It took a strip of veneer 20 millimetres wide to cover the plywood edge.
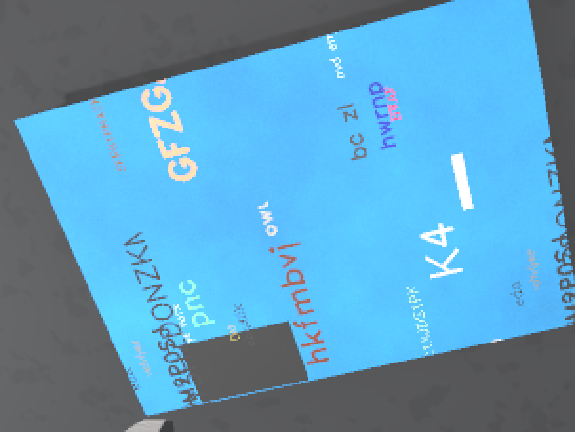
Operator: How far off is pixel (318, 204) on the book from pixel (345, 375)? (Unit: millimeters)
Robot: About 73 millimetres
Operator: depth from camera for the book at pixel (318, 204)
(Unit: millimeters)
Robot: About 248 millimetres
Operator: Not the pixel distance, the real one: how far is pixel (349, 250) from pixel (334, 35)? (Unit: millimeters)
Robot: About 71 millimetres
